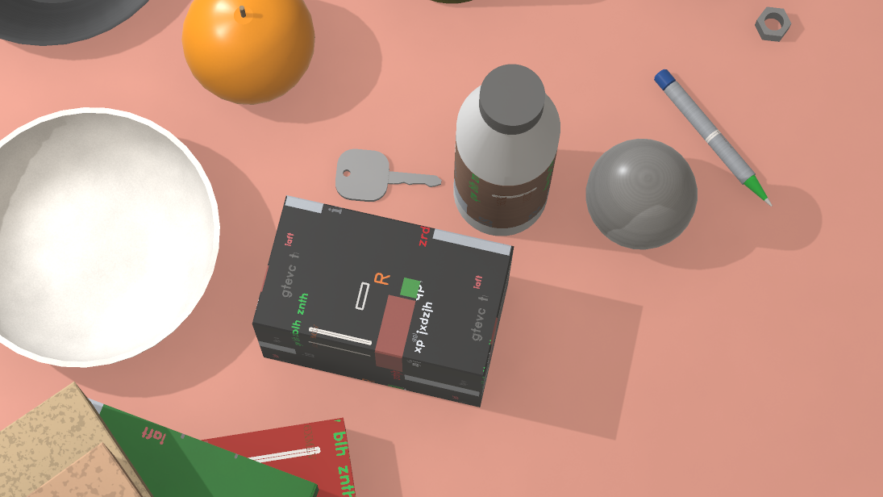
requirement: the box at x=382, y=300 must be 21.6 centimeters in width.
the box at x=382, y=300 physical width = 11.4 centimeters
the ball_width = 5.5 centimeters
